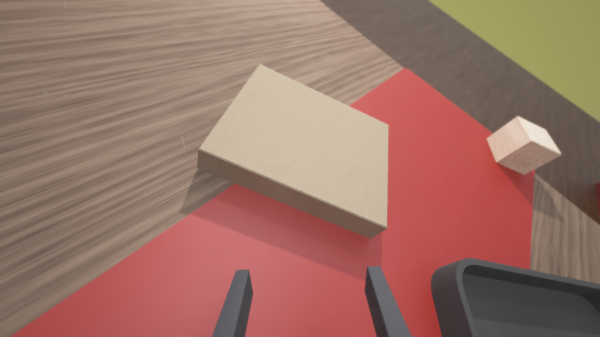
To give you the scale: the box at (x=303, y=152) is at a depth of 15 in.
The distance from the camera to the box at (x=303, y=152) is 15 in.
